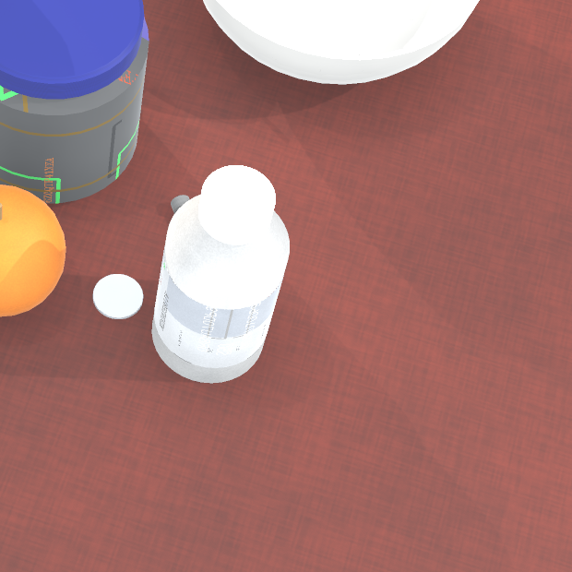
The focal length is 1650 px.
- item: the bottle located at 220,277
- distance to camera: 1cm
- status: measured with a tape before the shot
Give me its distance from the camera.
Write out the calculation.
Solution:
1cm can't be right, so I'll go by the picture.
Physical size ≈ 5.1 cm
Endpoints: (162, 259), (279, 288)
Apparent size = √((279 - 162)² + (288 - 259)²) = 121 px
Distance = focal length · physical size / apparent size = 1650 · 5.1 / 121 = 69.5 cm
